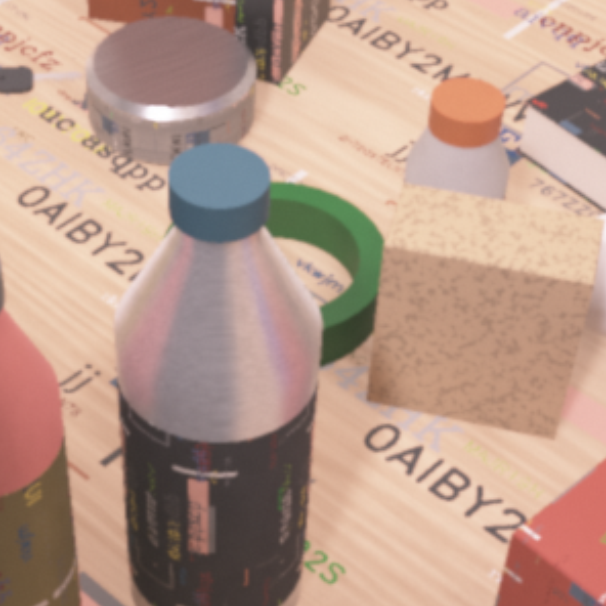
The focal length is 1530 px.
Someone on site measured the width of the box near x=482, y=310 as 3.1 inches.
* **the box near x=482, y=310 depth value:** 23.2 inches.
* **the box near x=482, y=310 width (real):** 3.1 inches.
